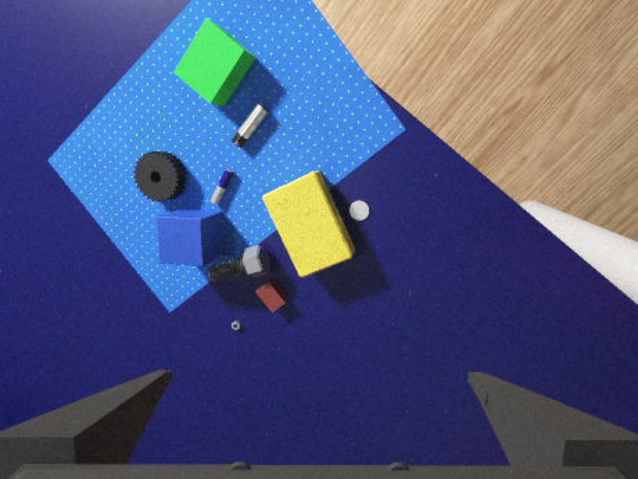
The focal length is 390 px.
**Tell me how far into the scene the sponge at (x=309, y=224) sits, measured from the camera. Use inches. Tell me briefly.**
Maybe 16 inches.

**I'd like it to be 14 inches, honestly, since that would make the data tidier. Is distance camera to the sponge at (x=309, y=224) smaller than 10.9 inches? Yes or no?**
No

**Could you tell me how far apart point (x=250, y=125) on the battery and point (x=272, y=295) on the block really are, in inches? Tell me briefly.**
approx 7.6 inches

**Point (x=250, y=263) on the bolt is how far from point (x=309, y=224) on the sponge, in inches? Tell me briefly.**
About 3.4 inches apart.

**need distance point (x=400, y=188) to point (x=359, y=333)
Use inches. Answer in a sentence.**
The distance is about 7.1 inches.

